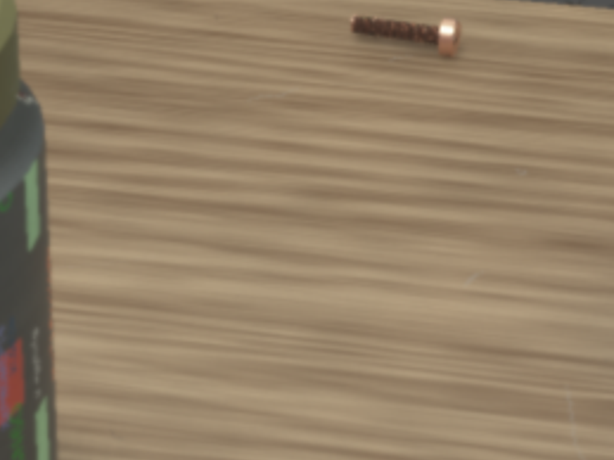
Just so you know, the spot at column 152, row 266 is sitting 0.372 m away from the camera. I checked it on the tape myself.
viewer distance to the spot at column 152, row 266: 0.372 m.
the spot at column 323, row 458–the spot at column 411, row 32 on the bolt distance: 0.145 m.
